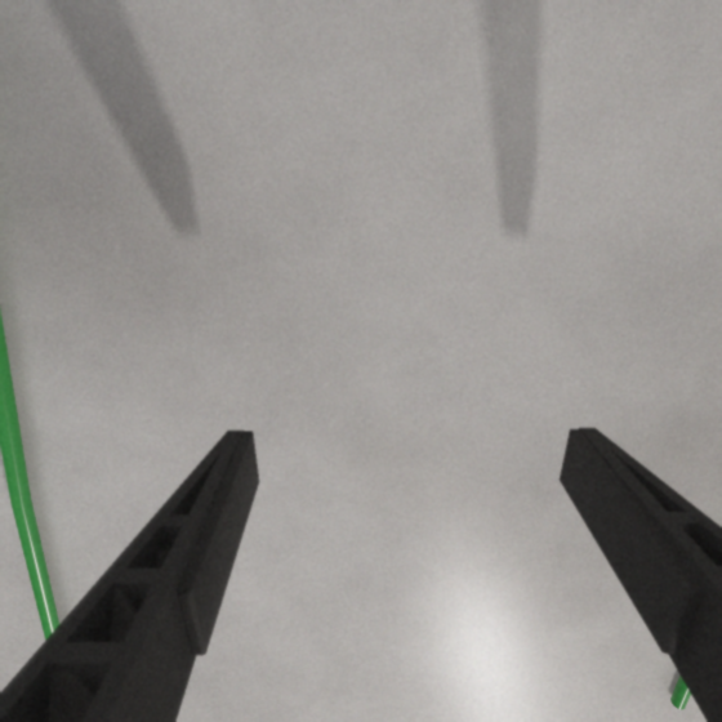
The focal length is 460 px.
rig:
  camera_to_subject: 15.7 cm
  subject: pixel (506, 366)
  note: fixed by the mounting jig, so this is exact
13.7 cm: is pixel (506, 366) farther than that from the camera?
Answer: yes
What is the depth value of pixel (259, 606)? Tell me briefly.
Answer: The depth of pixel (259, 606) is 21 cm.
